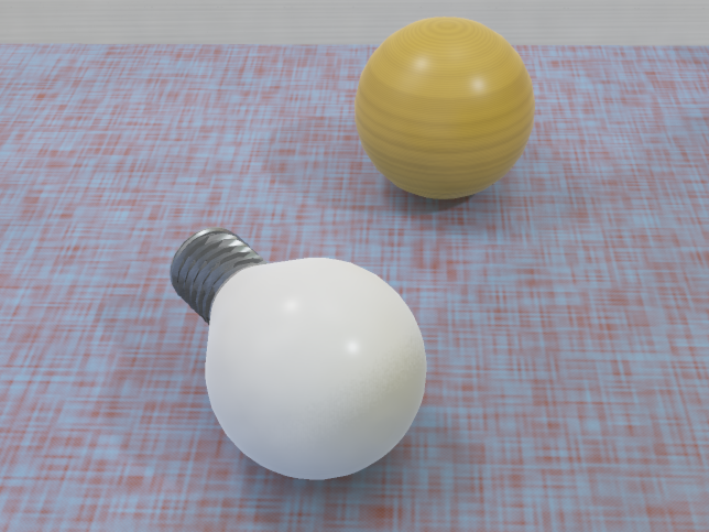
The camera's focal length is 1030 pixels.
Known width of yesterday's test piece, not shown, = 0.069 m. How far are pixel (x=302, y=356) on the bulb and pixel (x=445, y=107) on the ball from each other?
It comes to 0.134 m.

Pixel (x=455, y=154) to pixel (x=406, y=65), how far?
Straight line: 0.035 m.

